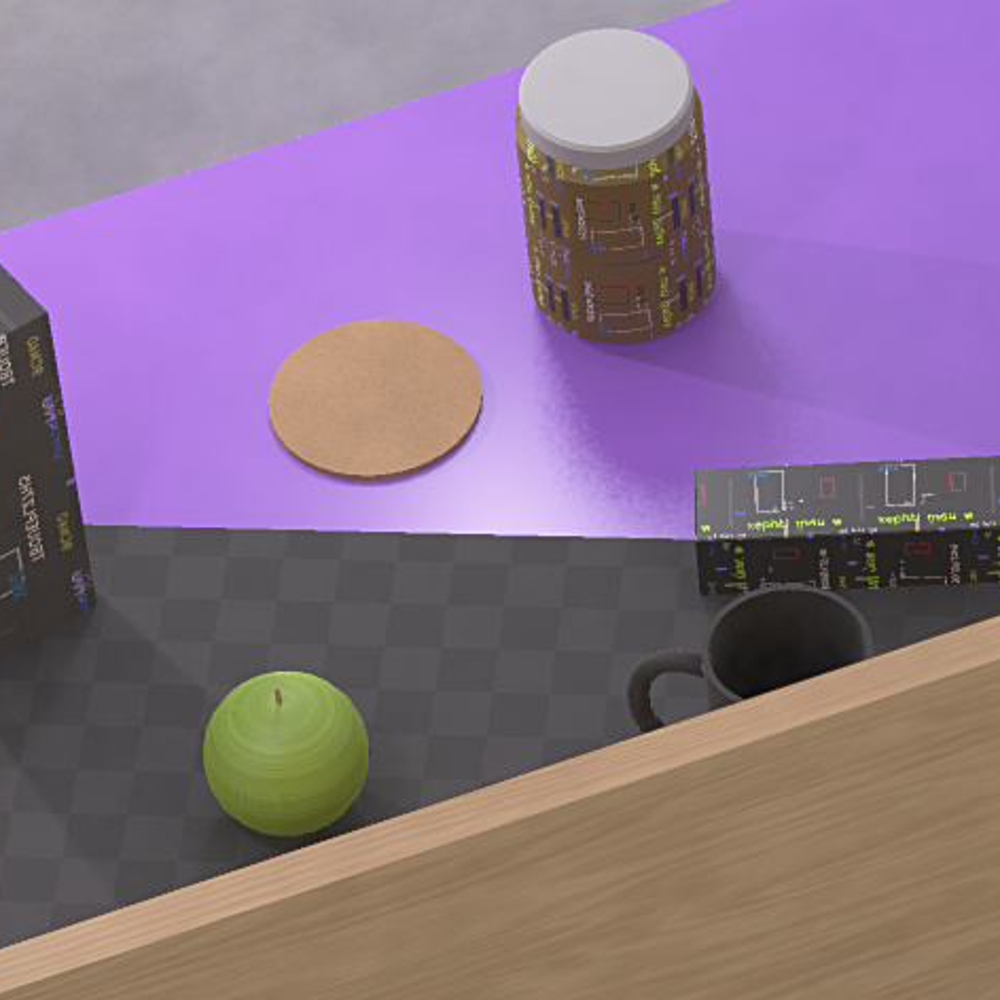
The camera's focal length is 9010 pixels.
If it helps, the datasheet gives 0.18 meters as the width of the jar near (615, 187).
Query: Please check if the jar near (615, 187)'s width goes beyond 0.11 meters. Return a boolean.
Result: True
